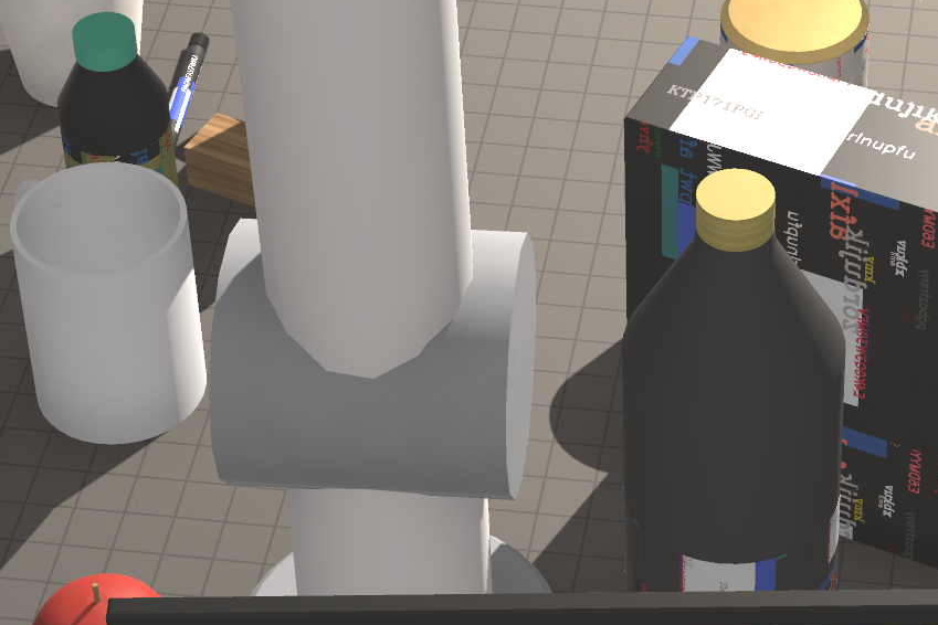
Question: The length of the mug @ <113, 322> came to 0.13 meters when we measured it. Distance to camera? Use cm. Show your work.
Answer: True span = 13.0 cm, as given
Edges: (89, 163), (133, 441)
Apparent span = √((133 − 89)² + (441 − 163)²) = 281 px
Focal length ≈ 3570 px
Depth = focal length × true span ÷ apparent span = 3570 × 13.0 ÷ 281 = 165.2 cm
